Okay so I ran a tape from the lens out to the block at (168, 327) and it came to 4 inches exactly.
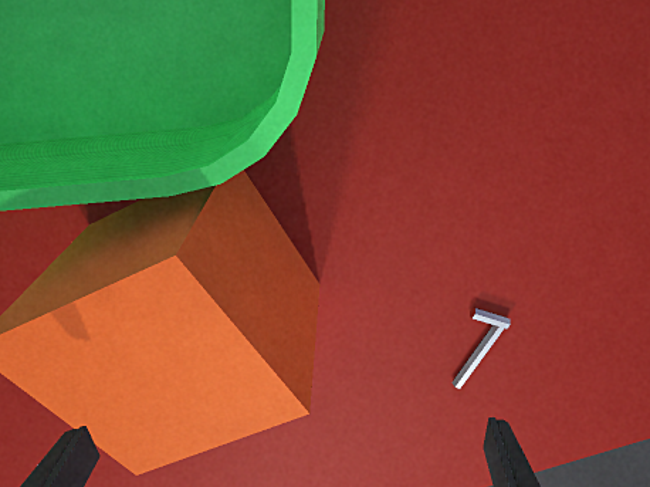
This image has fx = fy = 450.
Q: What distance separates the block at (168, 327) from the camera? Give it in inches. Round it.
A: 4 inches
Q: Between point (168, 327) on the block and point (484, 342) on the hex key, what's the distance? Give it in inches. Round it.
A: 5 inches
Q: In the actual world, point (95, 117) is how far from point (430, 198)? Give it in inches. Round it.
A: 4 inches
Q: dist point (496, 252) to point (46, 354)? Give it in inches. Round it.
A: 5 inches
